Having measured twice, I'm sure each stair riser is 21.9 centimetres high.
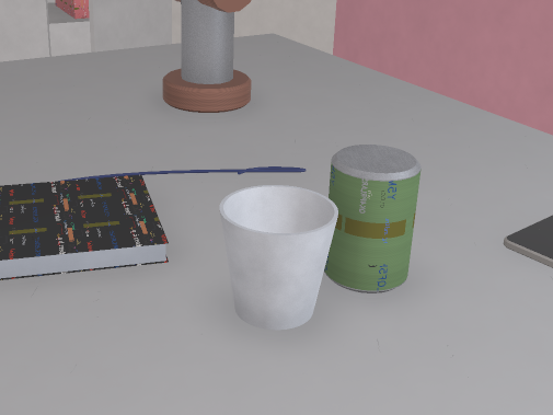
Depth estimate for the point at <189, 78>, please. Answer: roughly 110.7 centimetres
